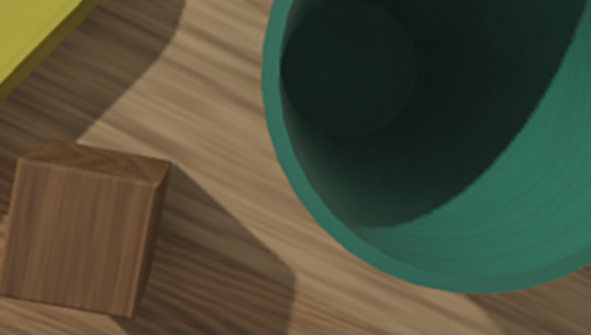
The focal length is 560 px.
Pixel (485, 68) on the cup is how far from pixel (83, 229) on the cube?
The distance from pixel (83, 229) on the cube to pixel (485, 68) on the cup is 0.12 metres.
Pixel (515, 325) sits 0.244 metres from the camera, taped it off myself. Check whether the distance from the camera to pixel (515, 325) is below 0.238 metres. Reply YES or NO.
NO.
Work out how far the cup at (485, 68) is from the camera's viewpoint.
The distance between the lens and the cup at (485, 68) is 0.173 metres.
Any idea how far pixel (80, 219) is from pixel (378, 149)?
The distance from pixel (80, 219) to pixel (378, 149) is 0.101 metres.
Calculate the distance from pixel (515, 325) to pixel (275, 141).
The 3D distance between pixel (515, 325) and pixel (275, 141) comes to 0.18 metres.
